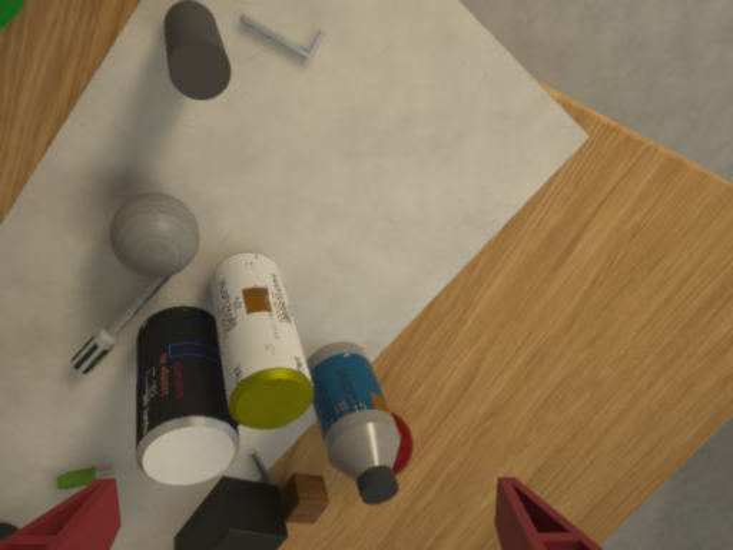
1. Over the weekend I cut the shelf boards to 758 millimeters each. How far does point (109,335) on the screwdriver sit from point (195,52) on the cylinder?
Approximately 250 millimeters.
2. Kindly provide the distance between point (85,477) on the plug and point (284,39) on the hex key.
Approximately 415 millimeters.
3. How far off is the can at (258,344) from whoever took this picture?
Approximately 382 millimeters.
